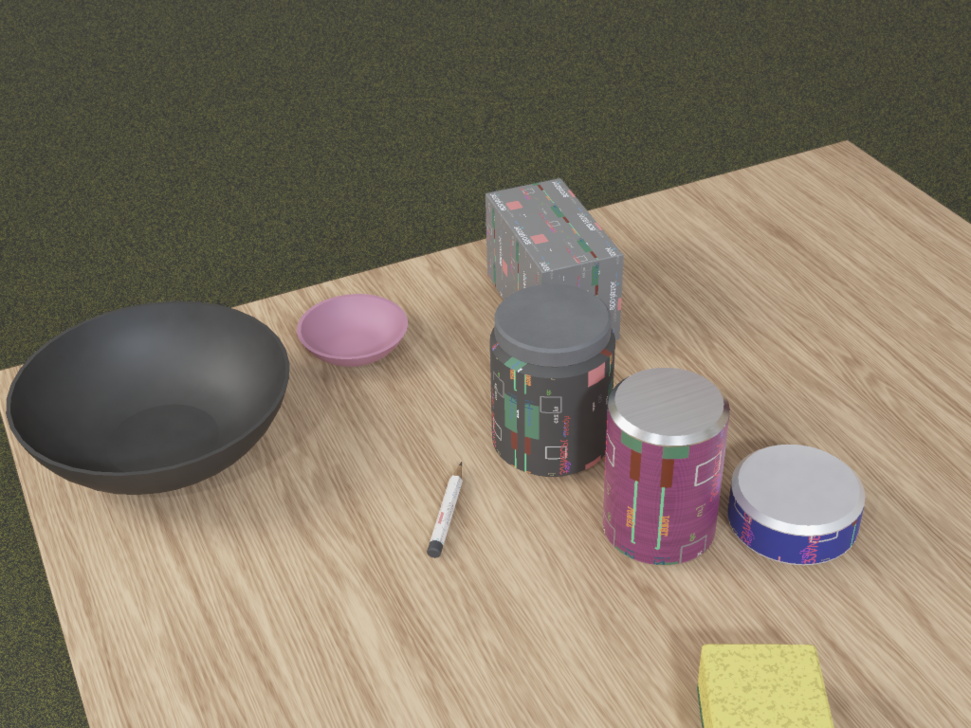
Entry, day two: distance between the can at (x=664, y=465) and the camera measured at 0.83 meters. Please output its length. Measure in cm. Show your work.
Depth: about 83.0 cm (as stated)
Edges: (657, 565), (671, 368)
Span in pixels = sqrt((671 - 657)^2 + (565 - 368)^2) = 197 px
Focal length: about 1320 px
Actual span = depth * span in pixels / focal length = 83.0 * 197 / 1320 = 12.4 cm
